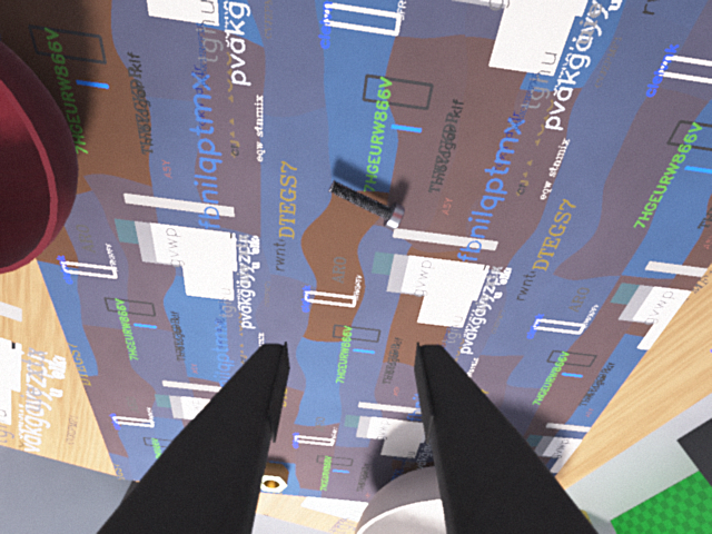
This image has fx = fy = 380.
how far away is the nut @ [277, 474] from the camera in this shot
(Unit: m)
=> 0.358
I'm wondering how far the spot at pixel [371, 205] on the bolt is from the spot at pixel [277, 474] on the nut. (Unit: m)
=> 0.285
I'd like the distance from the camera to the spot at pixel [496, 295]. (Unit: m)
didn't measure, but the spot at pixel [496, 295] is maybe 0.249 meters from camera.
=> 0.255
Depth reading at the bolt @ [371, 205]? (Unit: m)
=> 0.213
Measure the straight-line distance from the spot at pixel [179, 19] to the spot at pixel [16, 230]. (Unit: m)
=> 0.147
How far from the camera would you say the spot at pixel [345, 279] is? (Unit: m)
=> 0.252
